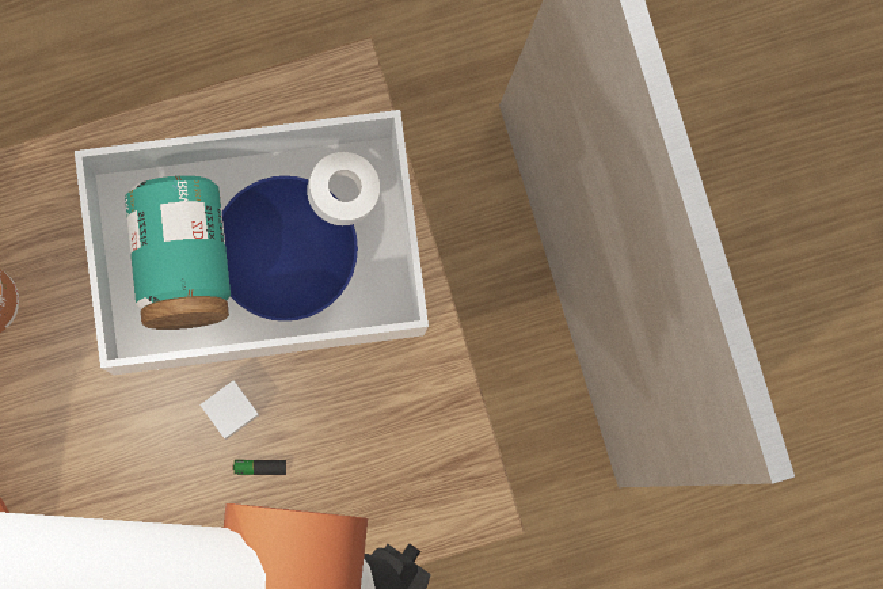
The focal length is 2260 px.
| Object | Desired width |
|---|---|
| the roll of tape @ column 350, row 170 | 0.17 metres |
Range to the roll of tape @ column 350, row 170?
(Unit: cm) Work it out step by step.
Physical size ~ 6.6 cm
Edge pixels: (312, 172), (375, 204)
Size in pixels = sqrt((375 - 312)**2 + (204 - 172)**2) = 71 px
Distance = focal length * physical size / size in pixels = 2260 * 6.6 / 71 = 210.1 cm
